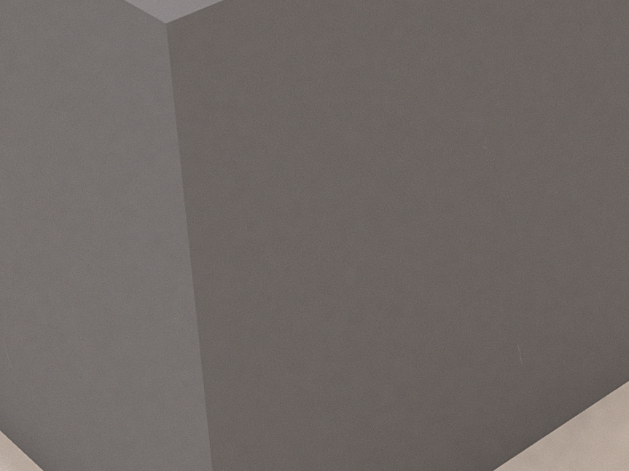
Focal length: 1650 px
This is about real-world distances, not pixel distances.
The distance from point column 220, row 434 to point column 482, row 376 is 0.11 m.
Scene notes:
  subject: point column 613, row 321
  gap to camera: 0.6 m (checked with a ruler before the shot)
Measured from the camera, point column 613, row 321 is 0.6 m away.
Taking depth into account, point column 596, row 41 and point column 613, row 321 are 0.12 m apart.
